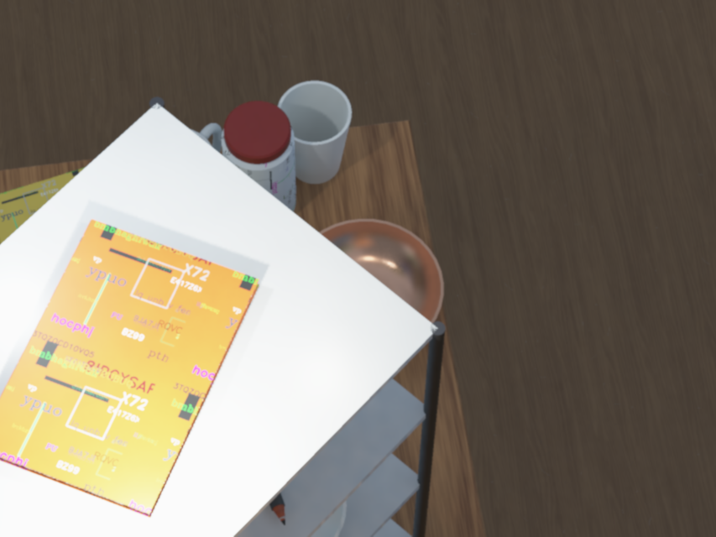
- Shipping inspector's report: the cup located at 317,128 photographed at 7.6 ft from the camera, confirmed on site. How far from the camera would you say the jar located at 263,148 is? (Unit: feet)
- 7.1 ft
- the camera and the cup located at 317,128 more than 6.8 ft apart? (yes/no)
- yes
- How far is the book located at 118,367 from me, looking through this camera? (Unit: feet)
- 5.6 ft
